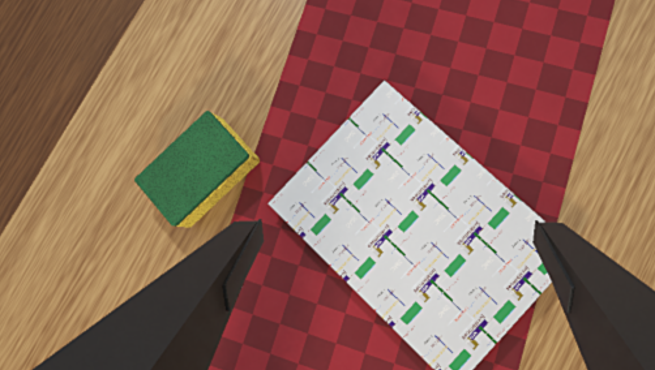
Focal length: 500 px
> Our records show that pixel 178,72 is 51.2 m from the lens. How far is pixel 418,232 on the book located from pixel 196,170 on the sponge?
20.2cm
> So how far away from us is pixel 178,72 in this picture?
Roughly 51.2cm. The 51.2 m figure must have the wrong number or unit.
